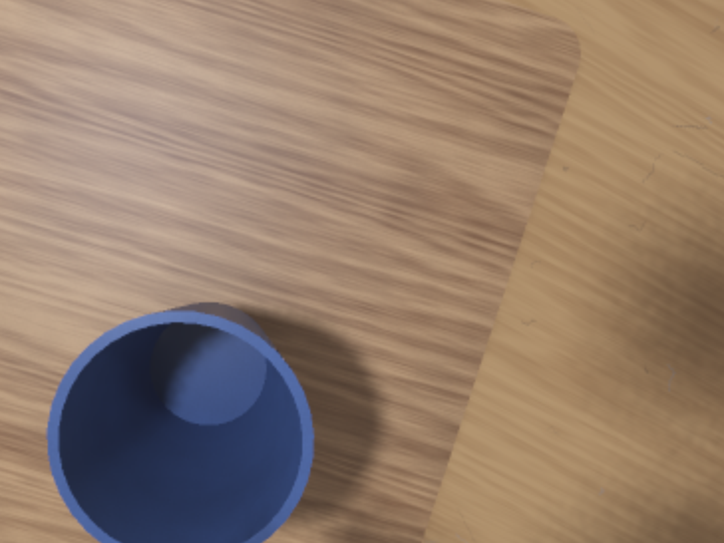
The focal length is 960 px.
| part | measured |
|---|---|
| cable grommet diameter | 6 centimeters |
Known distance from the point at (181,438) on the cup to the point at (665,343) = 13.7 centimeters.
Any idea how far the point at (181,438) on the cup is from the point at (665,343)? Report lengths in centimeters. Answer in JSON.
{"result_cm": 13.7}

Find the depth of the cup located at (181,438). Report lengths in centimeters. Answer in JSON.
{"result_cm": 24.7}

